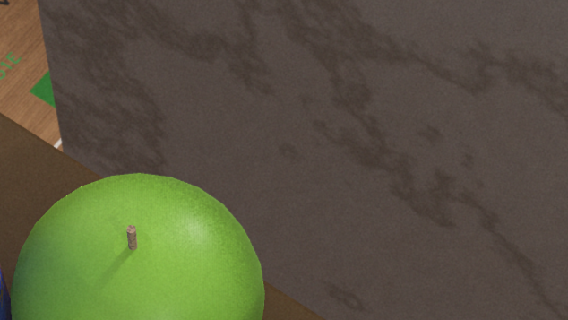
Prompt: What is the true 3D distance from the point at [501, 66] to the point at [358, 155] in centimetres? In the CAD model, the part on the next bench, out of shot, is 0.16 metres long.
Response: 16.7 centimetres

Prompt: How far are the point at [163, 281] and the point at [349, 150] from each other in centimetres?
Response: 48.7 centimetres

